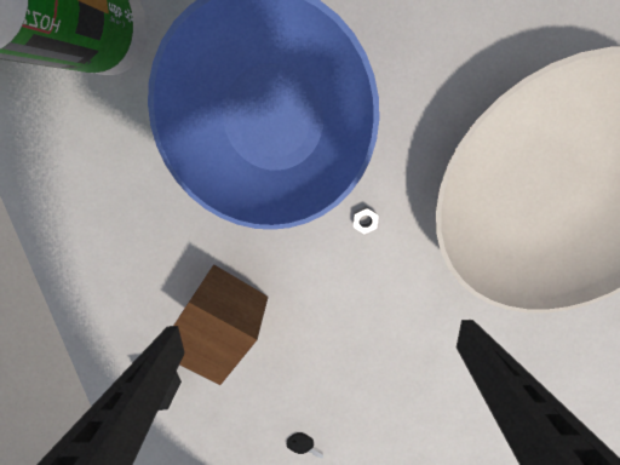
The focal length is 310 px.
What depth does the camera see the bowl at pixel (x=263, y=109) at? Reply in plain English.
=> The camera is separated from the bowl at pixel (x=263, y=109) by 20 cm.
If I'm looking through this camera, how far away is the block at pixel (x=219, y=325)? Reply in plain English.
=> Measured from the camera, the block at pixel (x=219, y=325) is 20 cm away.
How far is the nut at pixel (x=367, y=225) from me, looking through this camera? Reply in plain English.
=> The camera sees the nut at pixel (x=367, y=225) at a depth of 23 cm.
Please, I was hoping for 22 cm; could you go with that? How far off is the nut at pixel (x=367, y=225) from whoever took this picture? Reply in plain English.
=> The distance between the lens and the nut at pixel (x=367, y=225) is 23 cm.
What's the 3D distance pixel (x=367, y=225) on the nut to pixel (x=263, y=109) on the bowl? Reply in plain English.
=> Going straight from pixel (x=367, y=225) on the nut to pixel (x=263, y=109) on the bowl covers 11 cm.
